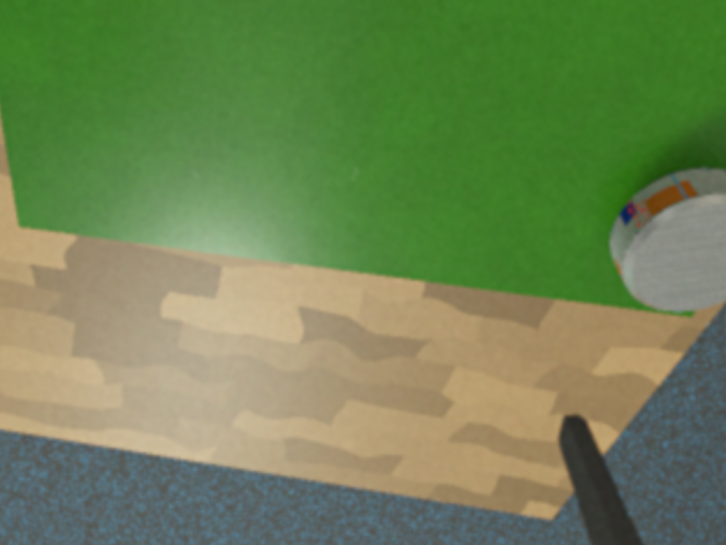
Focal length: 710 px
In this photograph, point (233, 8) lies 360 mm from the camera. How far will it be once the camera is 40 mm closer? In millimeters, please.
320 mm
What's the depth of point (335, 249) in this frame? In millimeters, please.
Approximately 454 mm
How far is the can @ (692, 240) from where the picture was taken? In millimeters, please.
Approximately 409 mm
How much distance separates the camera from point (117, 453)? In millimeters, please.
Approximately 1643 mm
